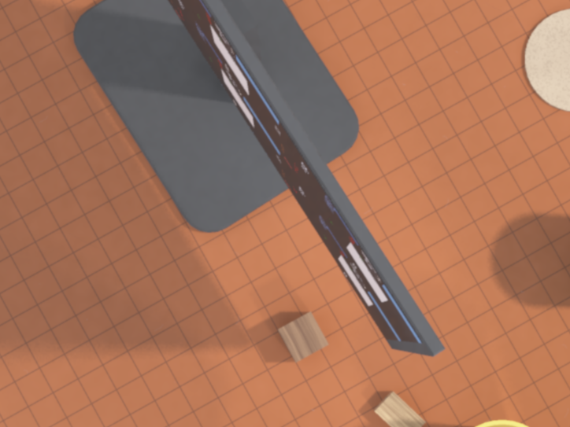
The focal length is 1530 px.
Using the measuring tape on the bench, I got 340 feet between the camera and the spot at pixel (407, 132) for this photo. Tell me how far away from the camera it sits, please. That 340 feet doesn't fit this picture. I'd estimate 4.3 feet.
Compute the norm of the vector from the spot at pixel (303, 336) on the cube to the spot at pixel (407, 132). 0.6 feet
